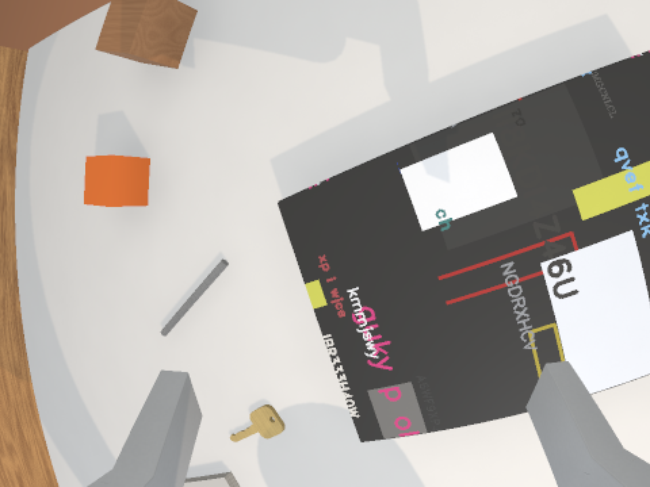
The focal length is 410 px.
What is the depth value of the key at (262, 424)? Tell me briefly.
Roughly 22.7 cm from the viewpoint.

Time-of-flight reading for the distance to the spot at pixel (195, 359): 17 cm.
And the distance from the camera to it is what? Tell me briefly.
17 cm.

